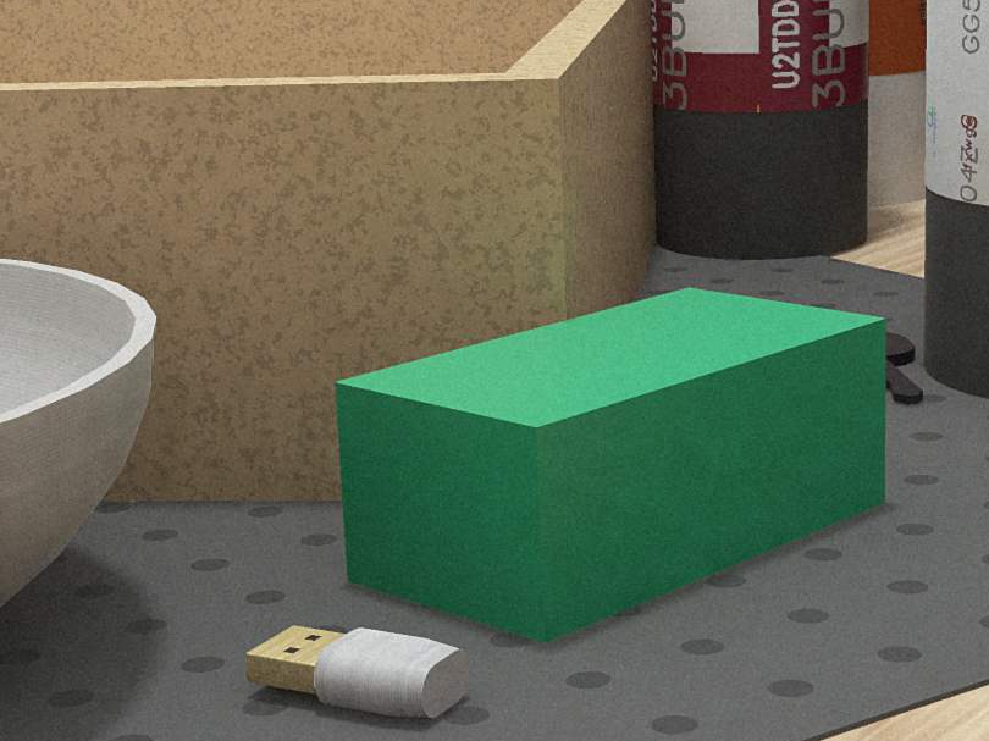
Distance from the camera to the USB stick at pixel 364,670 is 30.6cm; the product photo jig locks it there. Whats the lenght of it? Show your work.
Depth = 30.6 cm (your figure)
Endpoints: (250, 650), (467, 686)
Span in the image = √((467 − 250)² + (686 − 650)²) = 220 px
Focal length ≈ 2200 px
True span = depth × span in the image ÷ focal length = 30.6 × 220 ÷ 2200 = 3.1 cm
